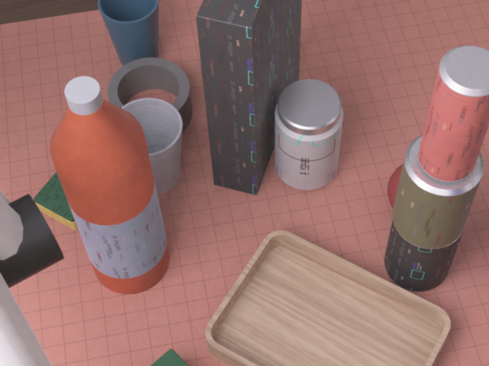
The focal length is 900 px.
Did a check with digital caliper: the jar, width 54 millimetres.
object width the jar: 54 millimetres
